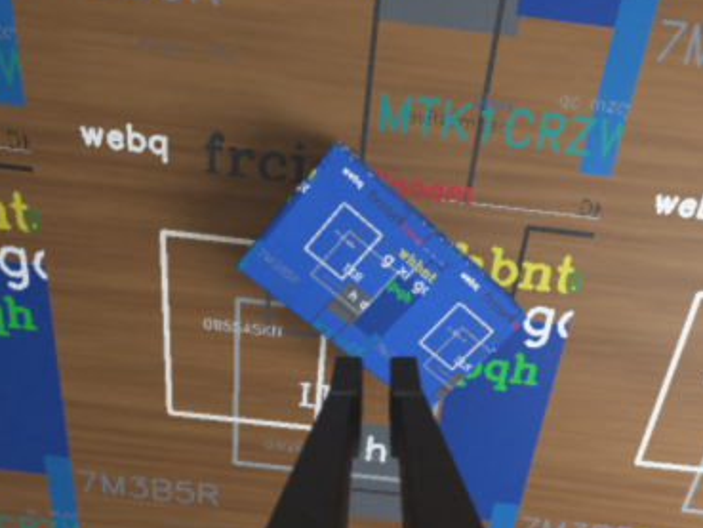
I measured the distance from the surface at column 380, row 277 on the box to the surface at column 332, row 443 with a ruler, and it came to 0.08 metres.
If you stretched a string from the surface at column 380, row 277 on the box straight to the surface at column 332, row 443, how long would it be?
0.08 metres

